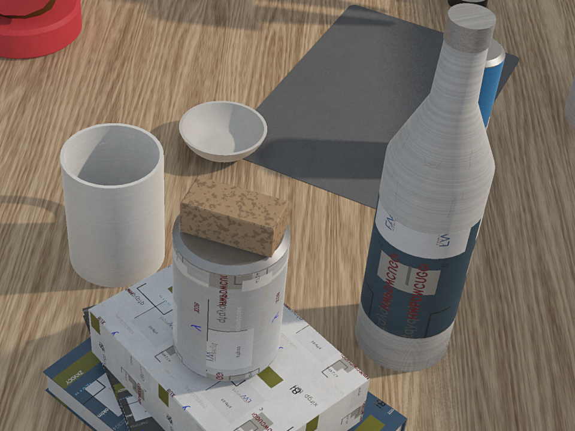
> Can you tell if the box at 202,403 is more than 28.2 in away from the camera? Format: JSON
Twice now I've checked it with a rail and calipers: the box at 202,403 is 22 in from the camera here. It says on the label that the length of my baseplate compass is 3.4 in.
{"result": false}
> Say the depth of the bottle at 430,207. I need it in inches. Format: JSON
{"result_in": 22.6}
